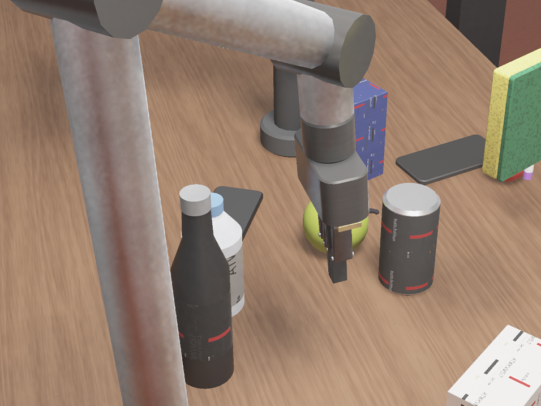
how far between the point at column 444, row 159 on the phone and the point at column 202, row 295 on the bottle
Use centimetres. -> Approximately 55.4 centimetres.
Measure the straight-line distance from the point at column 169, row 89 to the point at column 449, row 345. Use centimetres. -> Approximately 71.5 centimetres.
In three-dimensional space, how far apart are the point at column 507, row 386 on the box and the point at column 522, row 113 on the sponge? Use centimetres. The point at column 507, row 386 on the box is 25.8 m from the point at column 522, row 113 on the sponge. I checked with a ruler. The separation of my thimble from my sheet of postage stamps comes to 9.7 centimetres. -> That 25.8 m doesn't fit this picture. I'd estimate 25.8 centimetres.
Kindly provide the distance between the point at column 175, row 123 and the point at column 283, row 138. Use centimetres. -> Approximately 19.8 centimetres.
